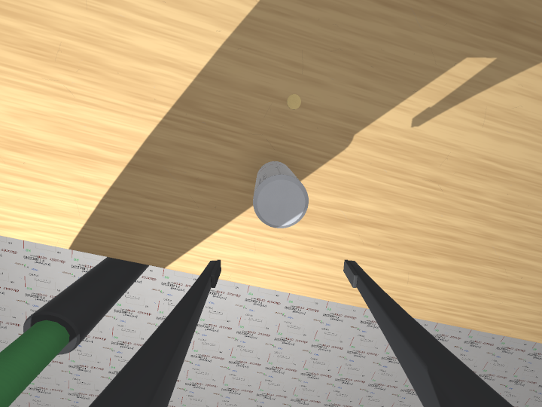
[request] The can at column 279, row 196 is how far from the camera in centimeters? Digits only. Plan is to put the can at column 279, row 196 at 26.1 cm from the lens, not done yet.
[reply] 21.2
